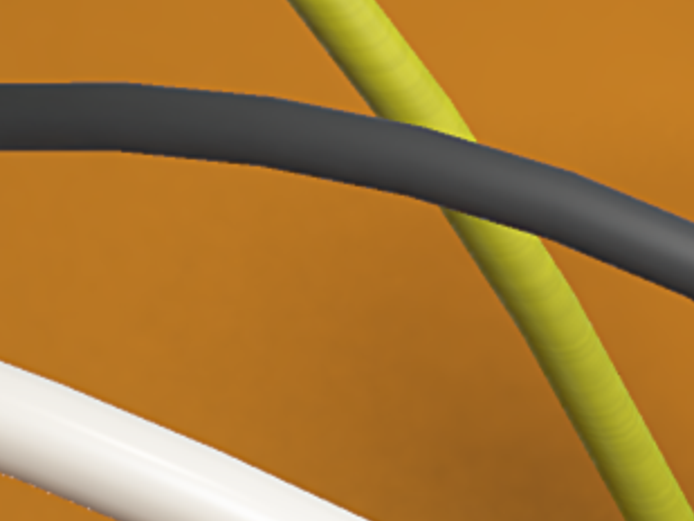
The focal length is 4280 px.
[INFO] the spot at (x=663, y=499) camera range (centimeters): 59
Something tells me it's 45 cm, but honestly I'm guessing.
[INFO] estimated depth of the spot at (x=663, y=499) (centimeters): 59
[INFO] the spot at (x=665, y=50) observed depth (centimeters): 87
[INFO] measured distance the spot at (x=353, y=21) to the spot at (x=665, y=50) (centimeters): 33
